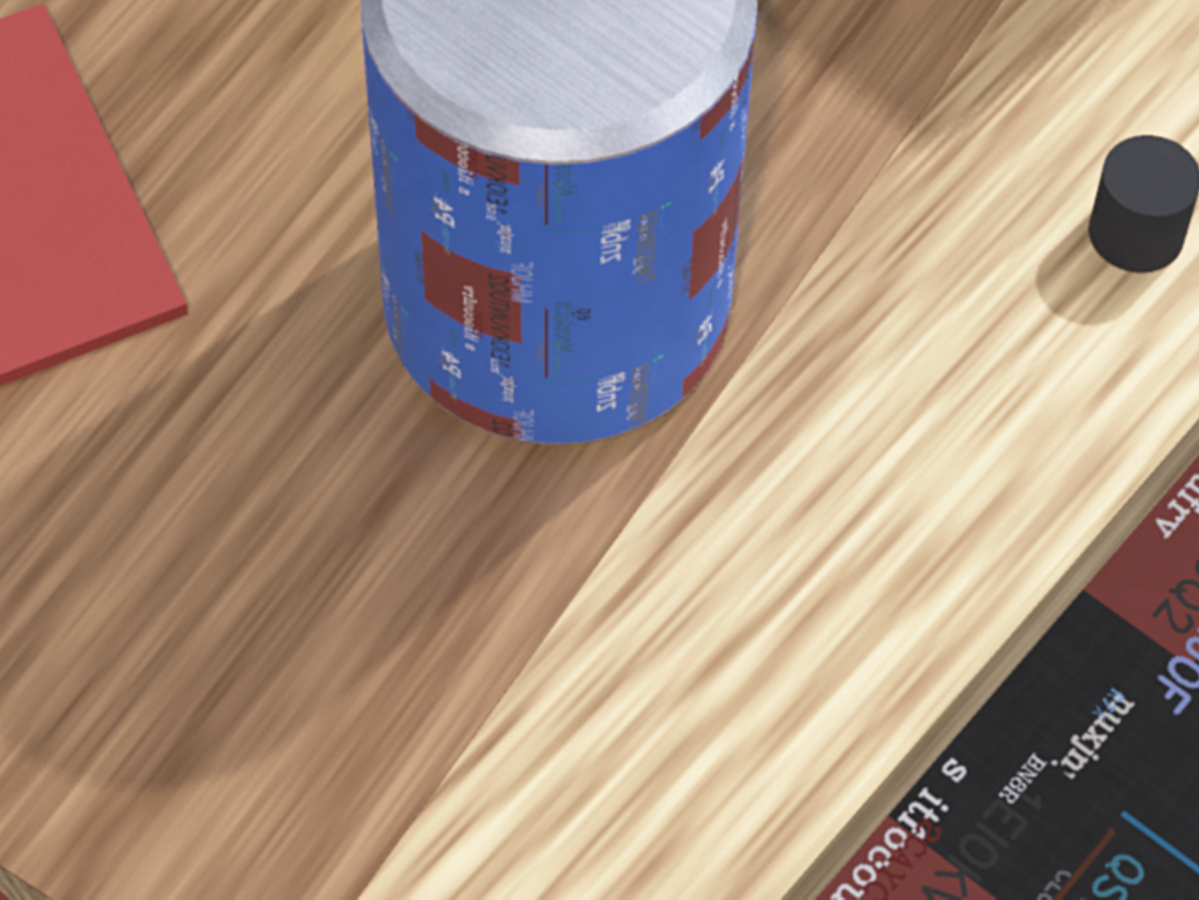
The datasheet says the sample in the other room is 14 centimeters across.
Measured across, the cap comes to 2 centimeters.
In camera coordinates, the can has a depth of 58.4 centimeters.
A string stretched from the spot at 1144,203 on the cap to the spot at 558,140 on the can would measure 15.8 centimeters.
